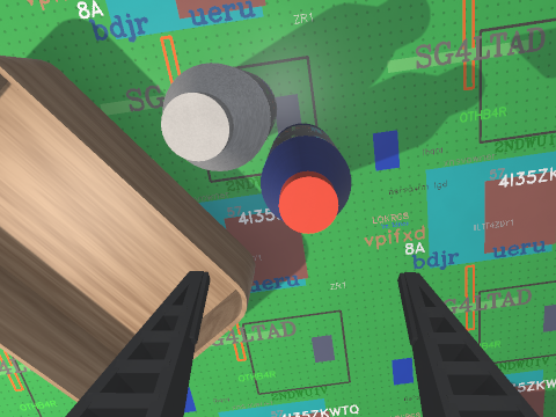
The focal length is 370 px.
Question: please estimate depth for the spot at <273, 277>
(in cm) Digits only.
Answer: 36

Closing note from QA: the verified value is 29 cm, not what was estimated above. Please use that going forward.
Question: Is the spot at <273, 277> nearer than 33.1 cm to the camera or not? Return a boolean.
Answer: True

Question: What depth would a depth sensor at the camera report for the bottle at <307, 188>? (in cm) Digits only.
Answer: 14.9

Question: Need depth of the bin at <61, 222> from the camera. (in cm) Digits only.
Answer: 28.1

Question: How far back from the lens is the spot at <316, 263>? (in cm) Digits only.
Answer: 28.5

